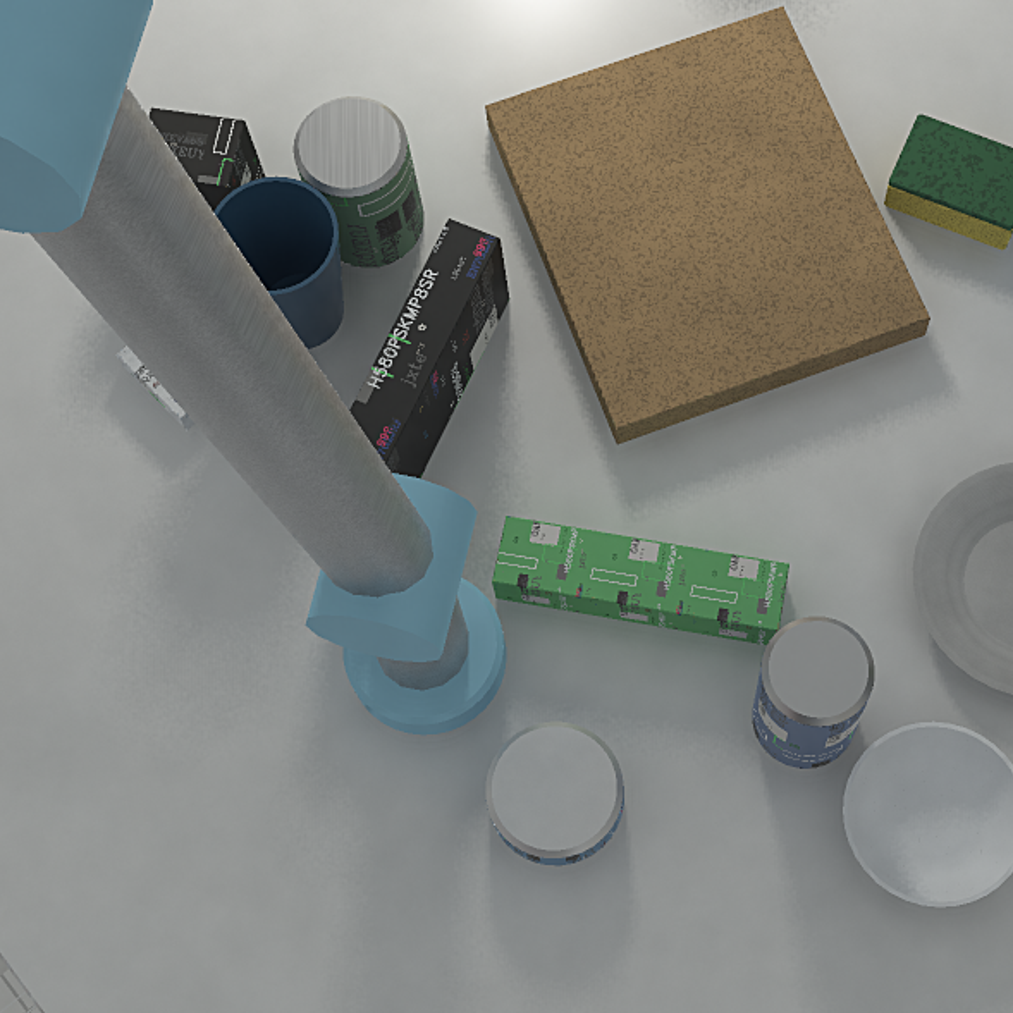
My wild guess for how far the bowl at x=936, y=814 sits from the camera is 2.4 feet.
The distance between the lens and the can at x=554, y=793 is 4.1 feet.
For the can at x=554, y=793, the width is 0.3 feet.
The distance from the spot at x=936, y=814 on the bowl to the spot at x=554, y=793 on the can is 0.8 feet.
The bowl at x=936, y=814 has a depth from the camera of 4.1 feet.
